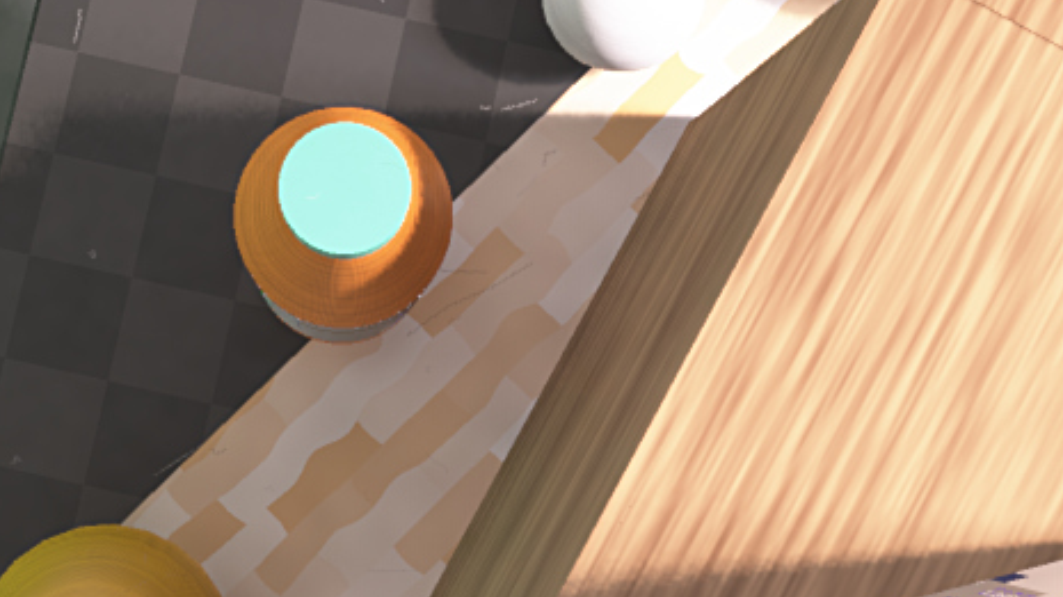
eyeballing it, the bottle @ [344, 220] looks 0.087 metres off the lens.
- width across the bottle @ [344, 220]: 0.056 metres
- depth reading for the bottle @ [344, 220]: 0.369 metres
